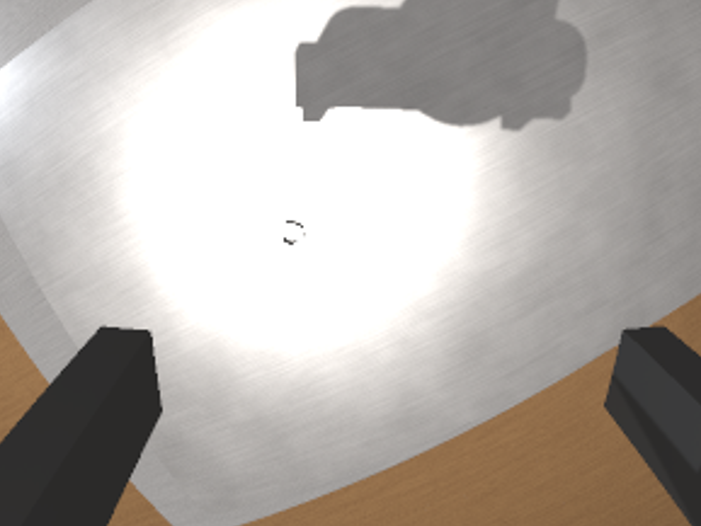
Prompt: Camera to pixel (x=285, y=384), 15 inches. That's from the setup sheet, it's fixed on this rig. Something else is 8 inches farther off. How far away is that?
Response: 23 inches.

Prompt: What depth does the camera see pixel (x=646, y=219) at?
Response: 13.5 inches.

